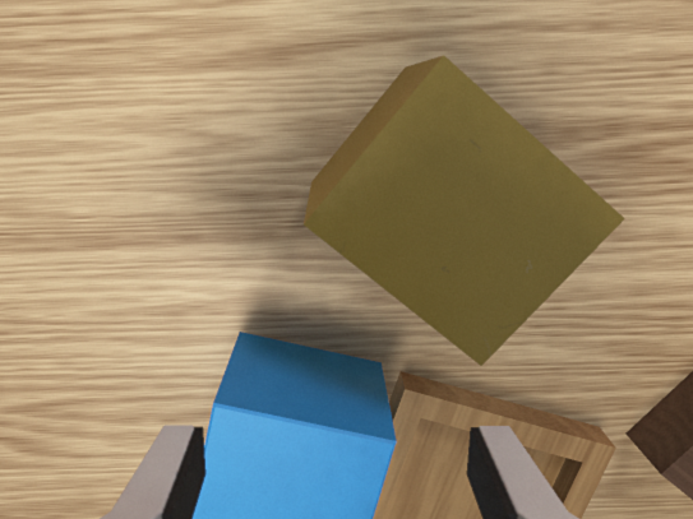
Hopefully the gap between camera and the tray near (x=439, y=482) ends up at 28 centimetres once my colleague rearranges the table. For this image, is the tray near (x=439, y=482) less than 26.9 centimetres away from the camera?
yes

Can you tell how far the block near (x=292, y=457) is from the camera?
14.6 centimetres

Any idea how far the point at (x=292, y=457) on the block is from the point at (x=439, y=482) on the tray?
7.2 centimetres

